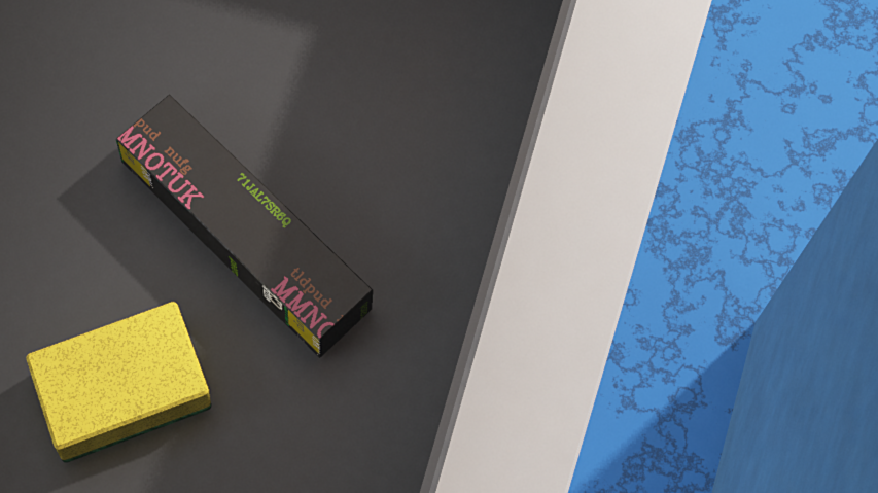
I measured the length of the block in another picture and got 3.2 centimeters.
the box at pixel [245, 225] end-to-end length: 19 centimeters.
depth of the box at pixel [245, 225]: 112 centimeters.
